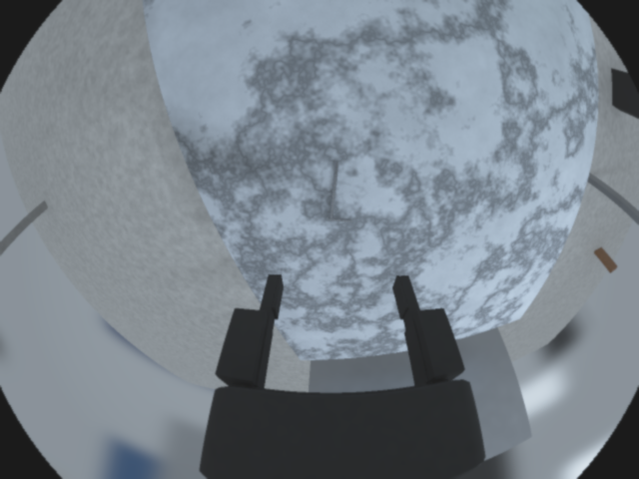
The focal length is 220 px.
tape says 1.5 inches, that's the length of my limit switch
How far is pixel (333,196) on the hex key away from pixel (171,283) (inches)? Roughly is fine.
Around 69 inches.
